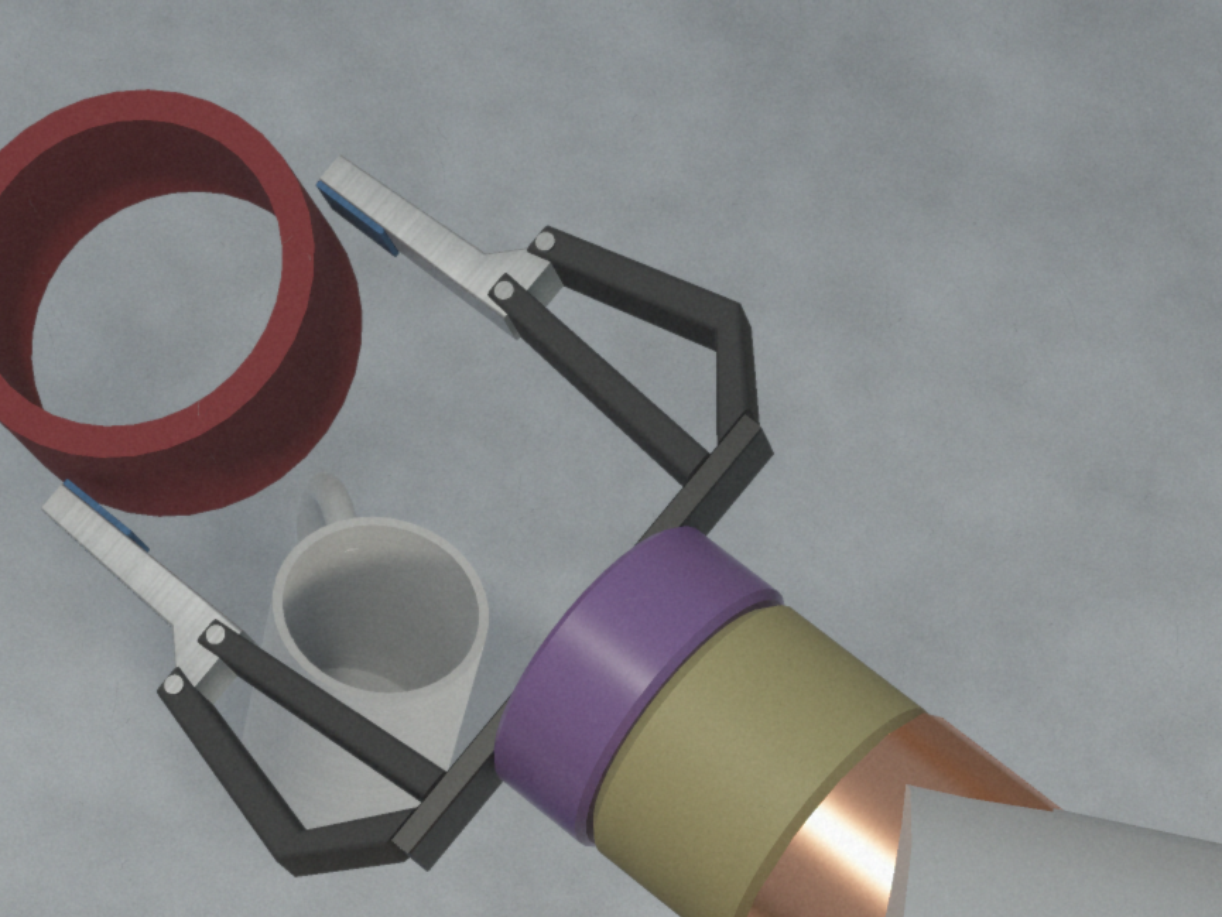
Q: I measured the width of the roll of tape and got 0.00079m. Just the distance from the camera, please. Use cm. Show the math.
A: 0.00079m can't be right, so I'll go by the picture.
Real span: about 8.9 cm
Opposite edges: (7, 428), (297, 179)
Span in the image = sqrt((297 - 7)^2 + (428 - 179)^2) = 382 px
Focal length: about 4410 px
Depth = focal length * real span / span in the image = 4410 * 8.9 / 382 = 102.7 cm
